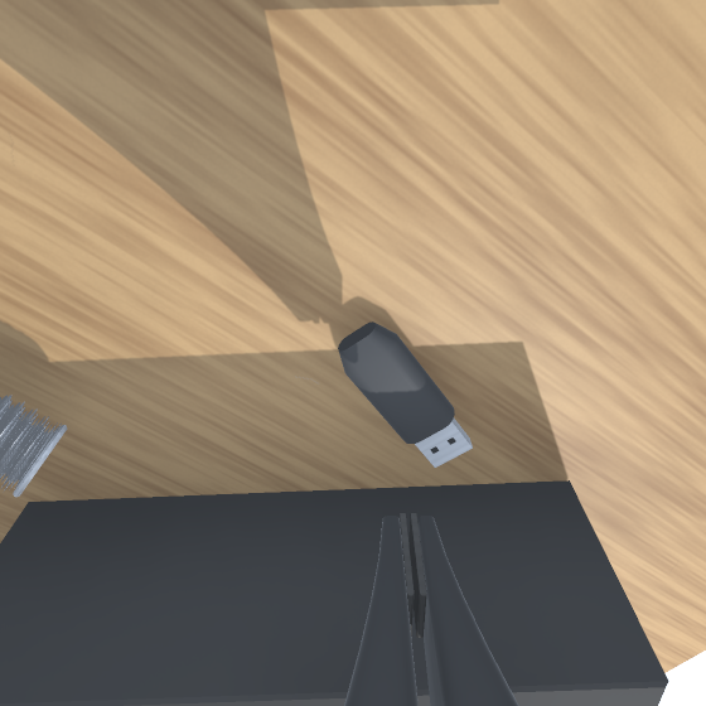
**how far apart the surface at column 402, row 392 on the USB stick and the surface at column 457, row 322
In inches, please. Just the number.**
0.9

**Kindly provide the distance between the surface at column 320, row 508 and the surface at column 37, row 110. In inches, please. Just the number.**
4.6

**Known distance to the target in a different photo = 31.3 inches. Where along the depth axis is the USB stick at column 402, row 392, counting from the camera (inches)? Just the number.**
5.3

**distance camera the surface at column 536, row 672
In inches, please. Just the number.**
4.5

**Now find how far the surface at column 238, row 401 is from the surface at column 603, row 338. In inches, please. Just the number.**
3.8

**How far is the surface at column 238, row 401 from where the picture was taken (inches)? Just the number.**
5.8

